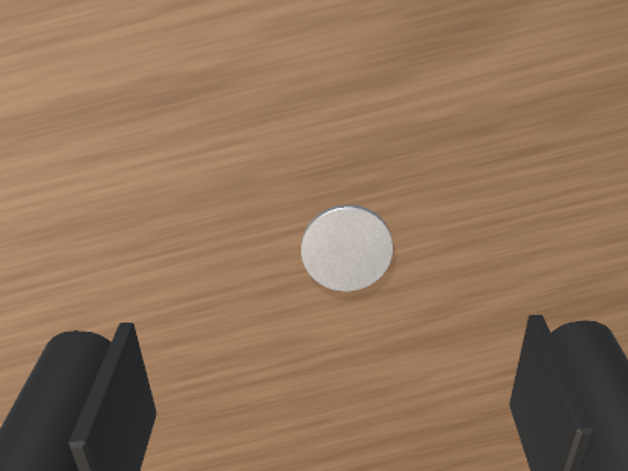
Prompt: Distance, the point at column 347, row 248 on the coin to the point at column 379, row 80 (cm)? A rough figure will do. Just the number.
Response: 4

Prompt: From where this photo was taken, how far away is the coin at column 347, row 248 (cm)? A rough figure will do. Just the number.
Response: 13

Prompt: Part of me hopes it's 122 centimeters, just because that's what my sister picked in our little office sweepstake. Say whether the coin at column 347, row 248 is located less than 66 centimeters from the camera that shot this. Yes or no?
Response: yes

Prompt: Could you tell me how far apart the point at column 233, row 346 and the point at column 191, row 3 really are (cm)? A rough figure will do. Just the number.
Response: 7

